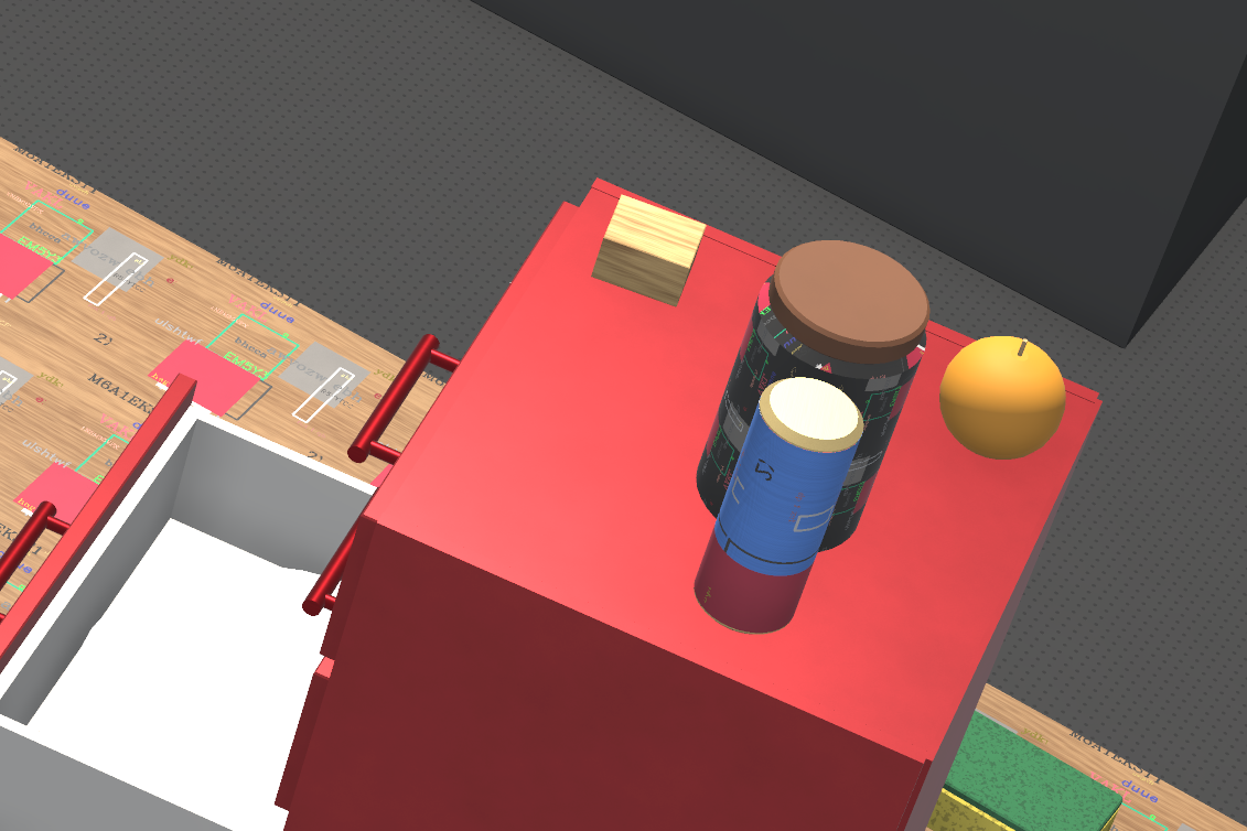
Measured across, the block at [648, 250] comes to 0.05 m.
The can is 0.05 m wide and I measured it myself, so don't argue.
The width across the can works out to 0.05 m.
